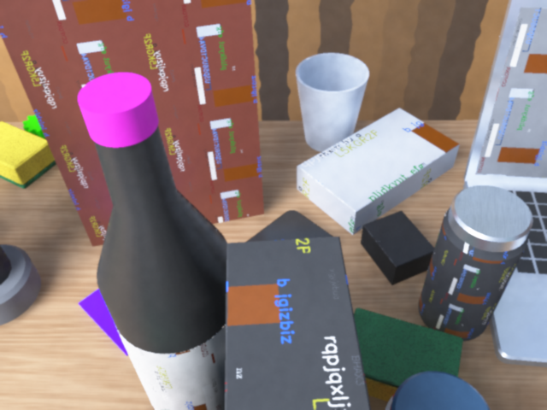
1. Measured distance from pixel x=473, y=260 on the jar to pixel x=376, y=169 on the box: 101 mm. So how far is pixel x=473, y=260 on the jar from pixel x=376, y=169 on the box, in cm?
I'll go with the given 10.1 centimetres.
